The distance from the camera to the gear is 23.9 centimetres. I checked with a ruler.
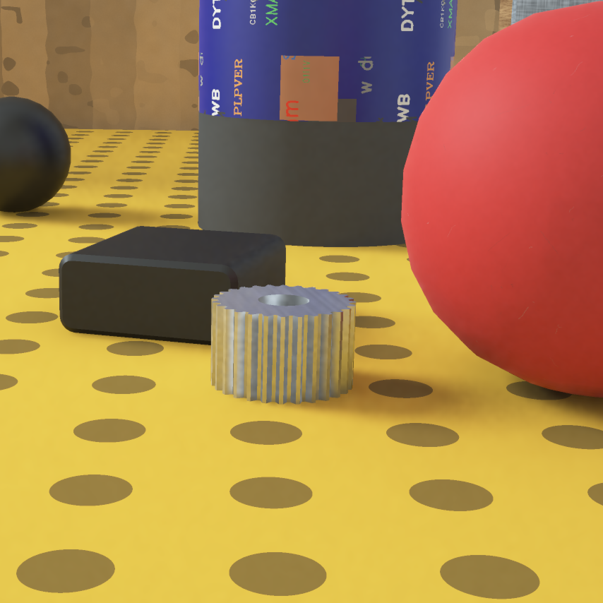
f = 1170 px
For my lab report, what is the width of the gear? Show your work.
Distance from the camera = 23.9 cm (your figure)
Edges: (211, 344), (354, 345)
Size in the image = sqrt((354 - 211)^2 + (345 - 344)^2) = 143 px
Real size = distance from the camera * size in the image / focal length = 23.9 * 143 / 1170 = 2.9 cm
